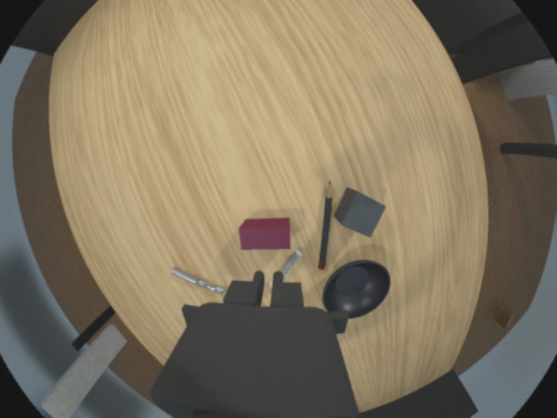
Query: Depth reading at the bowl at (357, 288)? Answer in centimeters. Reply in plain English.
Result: The depth at the bowl at (357, 288) is 29.4 centimetres.
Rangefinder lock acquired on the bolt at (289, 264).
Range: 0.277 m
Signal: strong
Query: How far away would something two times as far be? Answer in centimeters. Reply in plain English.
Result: That would be 55.4 centimetres.
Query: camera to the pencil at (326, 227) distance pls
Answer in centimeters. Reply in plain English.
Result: The depth at the pencil at (326, 227) is 26.7 centimetres.
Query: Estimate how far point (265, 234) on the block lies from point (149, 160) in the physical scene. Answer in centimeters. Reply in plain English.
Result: The straight-line distance between point (265, 234) on the block and point (149, 160) is 22.7 centimetres.
